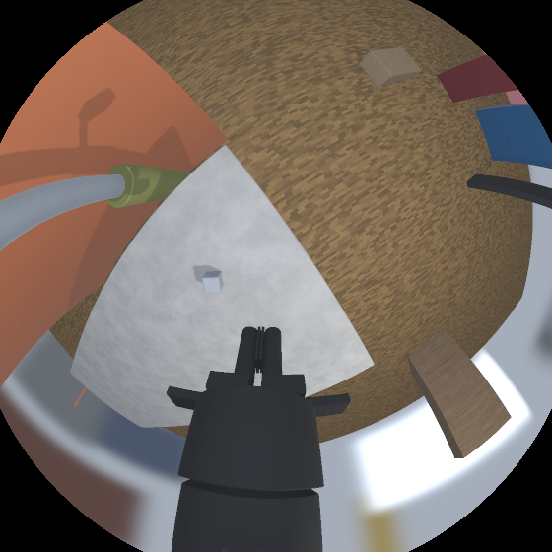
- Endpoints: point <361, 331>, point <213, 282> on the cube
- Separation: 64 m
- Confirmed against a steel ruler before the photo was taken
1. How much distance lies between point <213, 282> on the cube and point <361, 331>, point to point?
Roughly 63.8 inches. The 64 m figure must have the wrong number or unit.
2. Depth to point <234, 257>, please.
It's 13.3 inches away.
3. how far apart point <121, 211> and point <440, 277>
About 98.5 inches.
